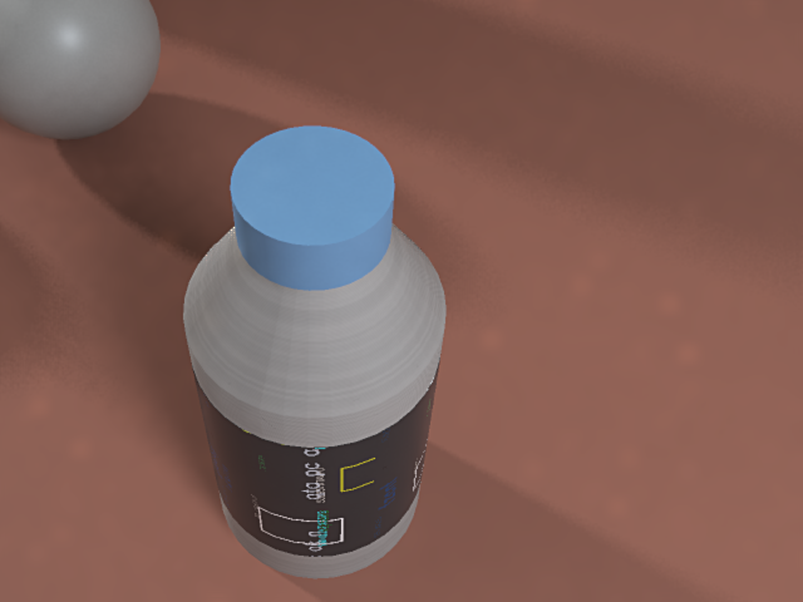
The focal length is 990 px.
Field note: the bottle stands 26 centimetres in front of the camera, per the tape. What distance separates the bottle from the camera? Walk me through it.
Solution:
Depth ≈ 26.0 cm (as stated)
There's nothing to calculate: the depth is 26.0 cm.
